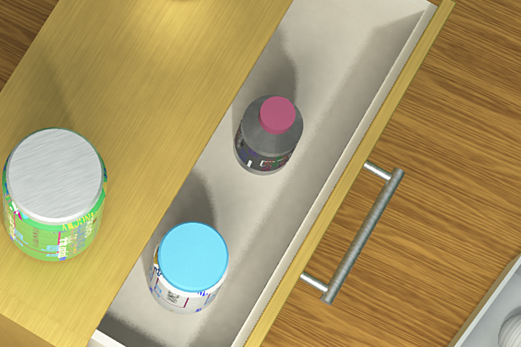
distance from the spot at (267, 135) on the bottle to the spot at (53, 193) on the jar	0.28 m
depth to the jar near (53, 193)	1.4 m
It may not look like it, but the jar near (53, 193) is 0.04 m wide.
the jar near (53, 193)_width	0.04 m
